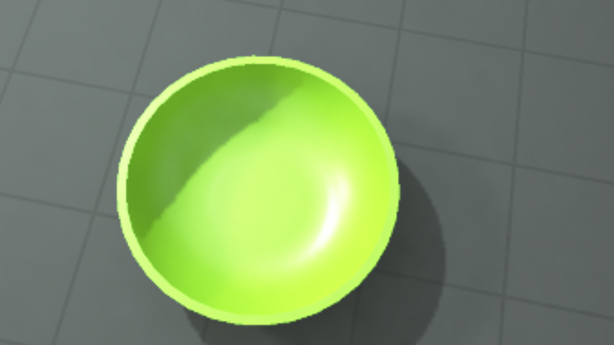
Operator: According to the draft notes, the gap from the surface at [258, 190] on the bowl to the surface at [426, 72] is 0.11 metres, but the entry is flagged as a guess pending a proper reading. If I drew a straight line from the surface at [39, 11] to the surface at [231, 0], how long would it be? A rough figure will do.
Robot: 0.08 metres or so.
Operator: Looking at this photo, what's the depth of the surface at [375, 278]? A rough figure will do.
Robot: Looks like 0.25 metres.
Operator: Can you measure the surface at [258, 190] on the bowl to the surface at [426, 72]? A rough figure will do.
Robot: Just about 0.08 metres.
